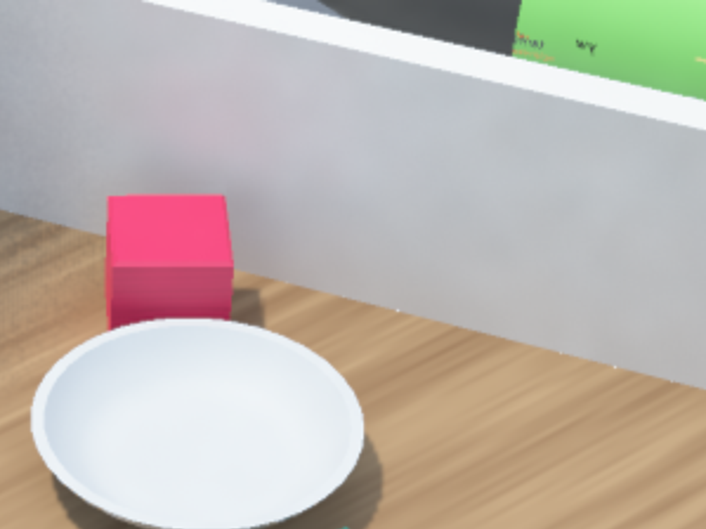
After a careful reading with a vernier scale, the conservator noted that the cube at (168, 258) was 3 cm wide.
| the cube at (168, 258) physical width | 3 cm |
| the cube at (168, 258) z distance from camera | 70 cm |
